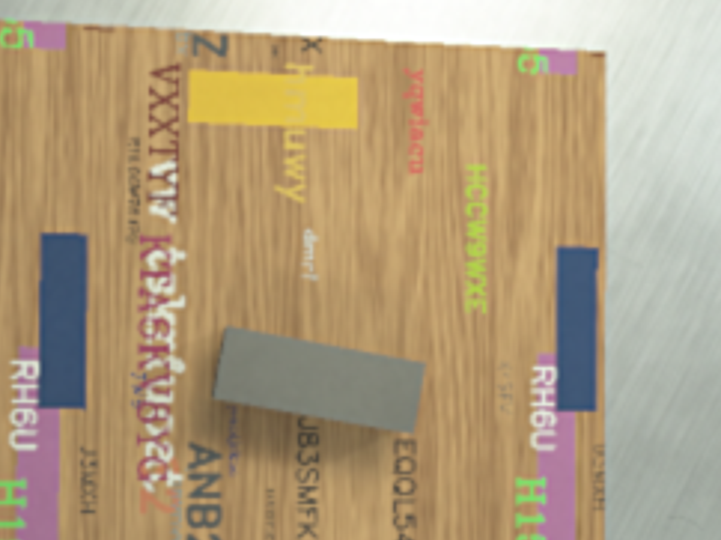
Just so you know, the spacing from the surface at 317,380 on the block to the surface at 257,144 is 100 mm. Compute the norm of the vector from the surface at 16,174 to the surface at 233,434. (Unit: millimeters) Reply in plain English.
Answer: 134 mm
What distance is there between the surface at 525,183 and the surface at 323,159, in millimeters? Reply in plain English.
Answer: 86 mm
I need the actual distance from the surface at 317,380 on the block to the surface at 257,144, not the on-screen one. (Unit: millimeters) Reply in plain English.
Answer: Using the given value, 100 mm.
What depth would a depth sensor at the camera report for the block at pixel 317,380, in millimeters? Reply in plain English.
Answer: 330 mm from the camera.
